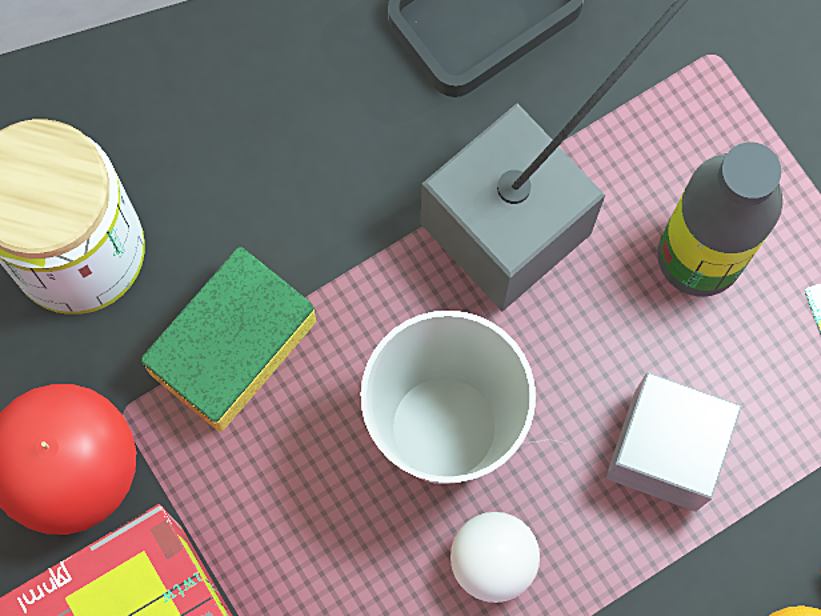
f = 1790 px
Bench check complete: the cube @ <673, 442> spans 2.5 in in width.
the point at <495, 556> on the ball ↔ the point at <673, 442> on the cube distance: 5.1 in
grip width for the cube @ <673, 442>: 2.5 in
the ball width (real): 2.1 in
